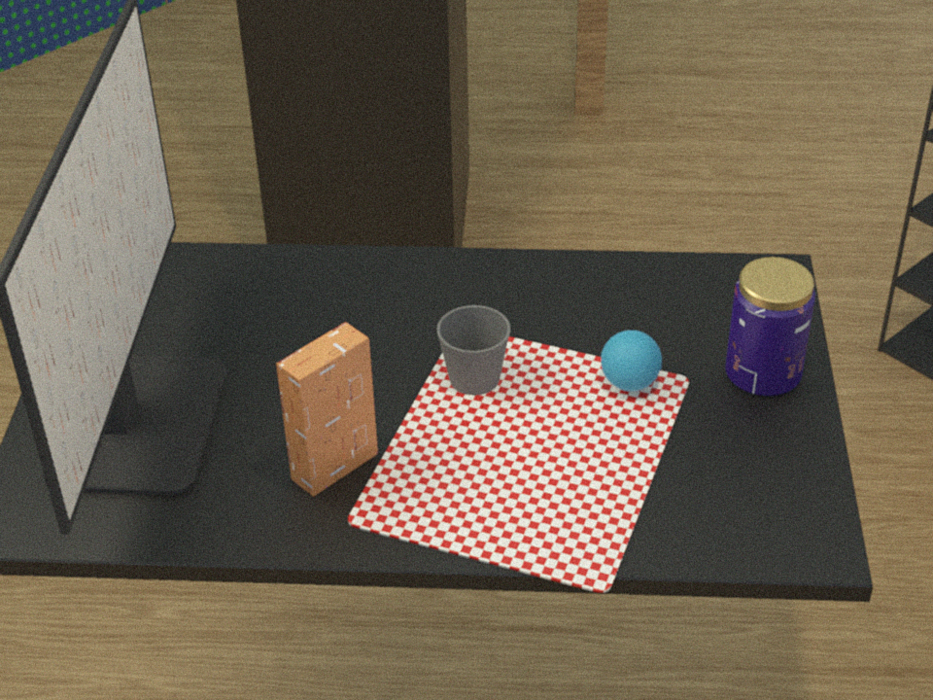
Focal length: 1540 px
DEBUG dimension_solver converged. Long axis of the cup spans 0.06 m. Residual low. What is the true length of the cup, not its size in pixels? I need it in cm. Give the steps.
Physical size = 6.0 cm (given)
No estimate is needed, so the answer is 6.0 cm.
